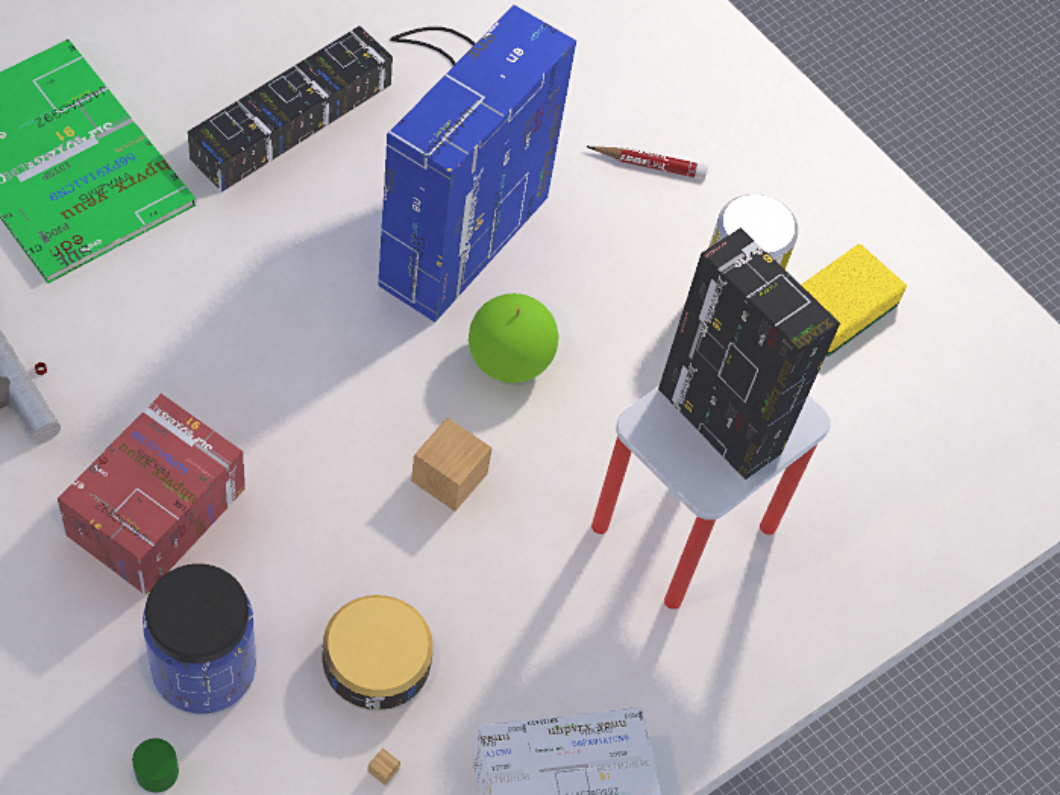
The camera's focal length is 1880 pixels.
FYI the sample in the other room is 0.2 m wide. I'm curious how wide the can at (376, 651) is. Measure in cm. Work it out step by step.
Distance from the camera ≈ 143.4 cm
Edges: (323, 652), (431, 652)
Apparent size = 431 - 323 = 108 px
Physical size = distance from the camera × apparent size / focal length = 143.4 × 108 / 1880 = 8.2 cm
